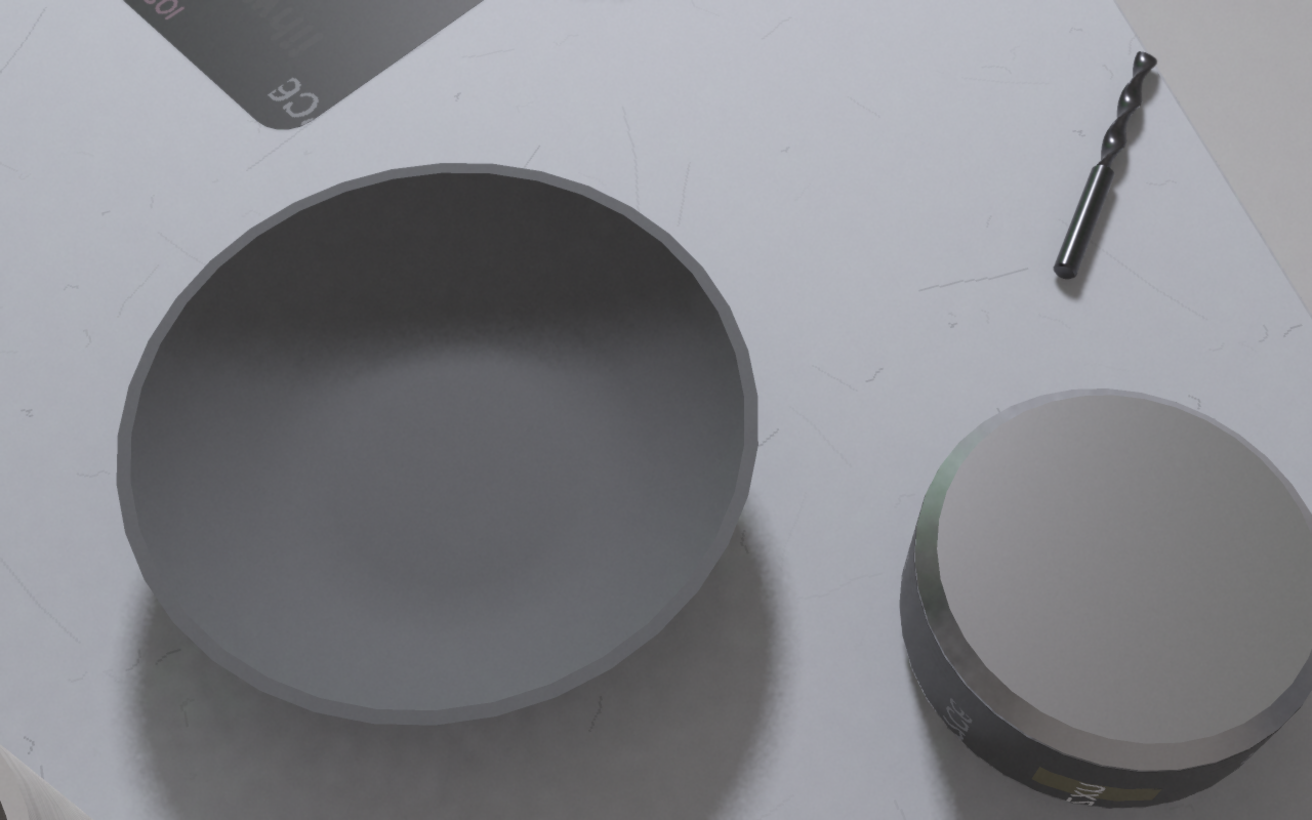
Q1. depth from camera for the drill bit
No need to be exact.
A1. 40 centimetres

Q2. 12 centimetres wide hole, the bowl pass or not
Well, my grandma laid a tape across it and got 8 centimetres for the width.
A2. yes

